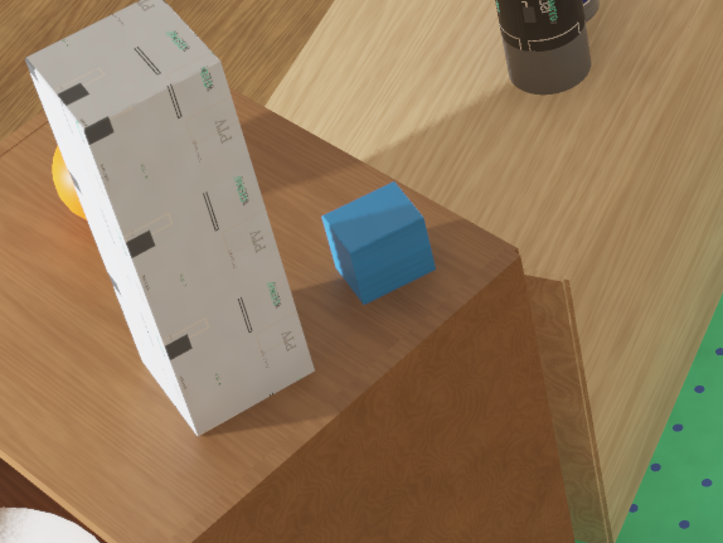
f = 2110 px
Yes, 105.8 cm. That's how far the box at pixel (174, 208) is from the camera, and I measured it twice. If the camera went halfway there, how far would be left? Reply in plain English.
It works out to 52.9 cm.

